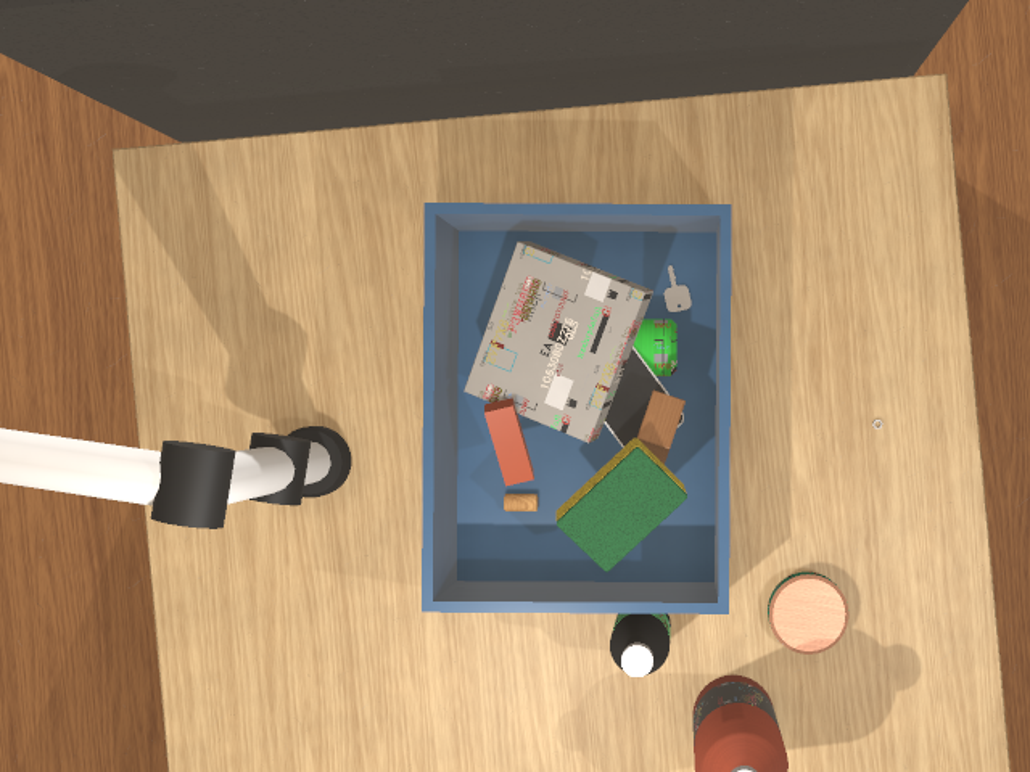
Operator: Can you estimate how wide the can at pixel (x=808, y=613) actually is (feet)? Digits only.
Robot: 0.3
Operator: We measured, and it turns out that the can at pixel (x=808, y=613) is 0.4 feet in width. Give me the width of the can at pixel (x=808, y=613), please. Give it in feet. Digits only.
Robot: 0.4
